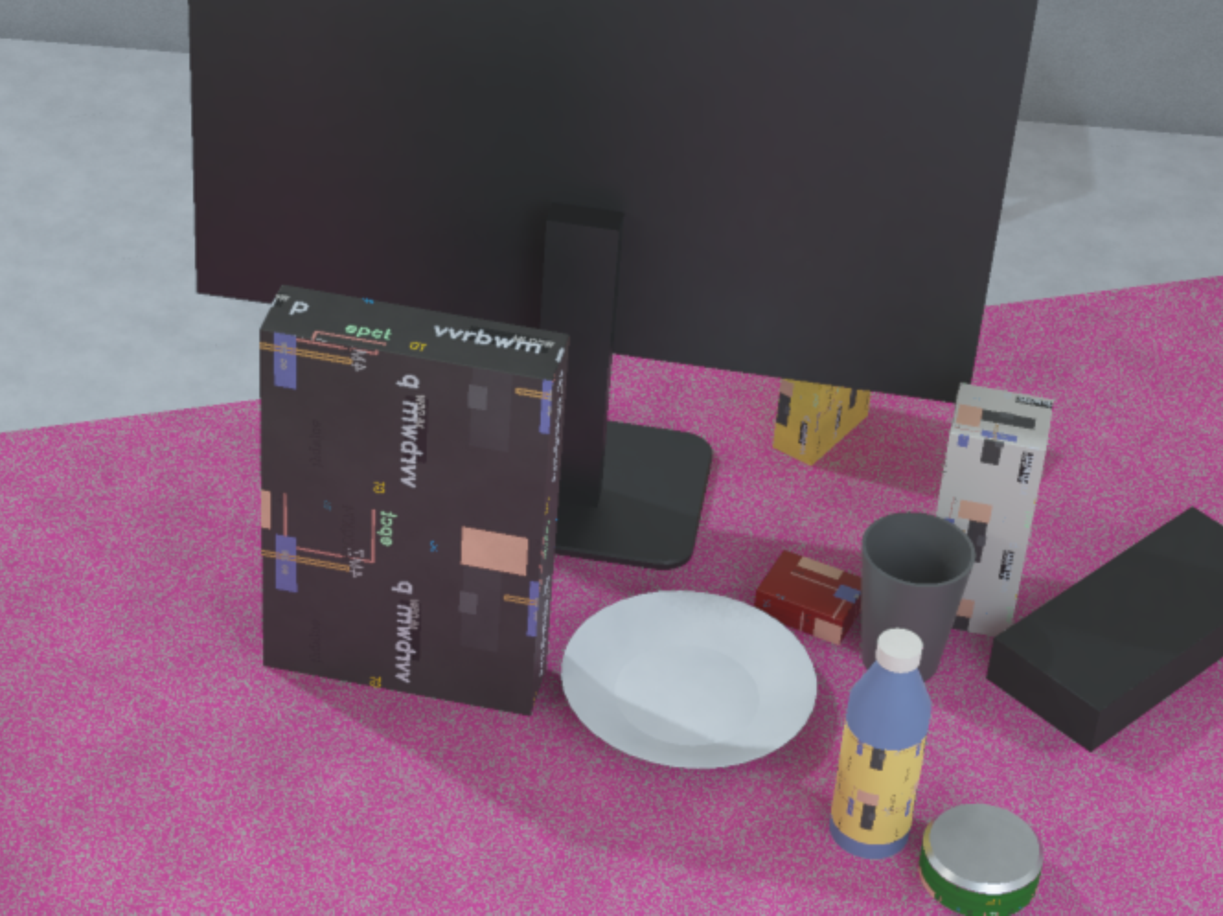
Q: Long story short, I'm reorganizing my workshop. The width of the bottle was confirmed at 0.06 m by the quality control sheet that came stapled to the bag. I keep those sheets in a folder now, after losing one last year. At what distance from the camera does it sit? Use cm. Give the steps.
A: True span = 6.0 cm (given)
Edge pixels: (842, 737), (924, 750)
Apparent span = sqrt((924 - 842)^2 + (750 - 737)^2) = 83 px
Focal length ≈ 2910 px
Distance from the camera = focal length * true span / apparent span = 2910 * 6.0 / 83 = 210.4 cm
